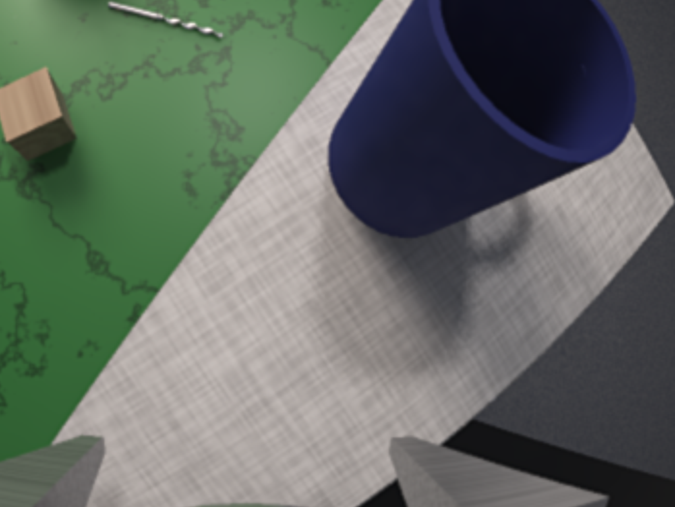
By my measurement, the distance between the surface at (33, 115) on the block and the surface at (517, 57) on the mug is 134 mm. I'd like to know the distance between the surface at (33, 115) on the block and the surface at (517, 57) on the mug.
134 mm

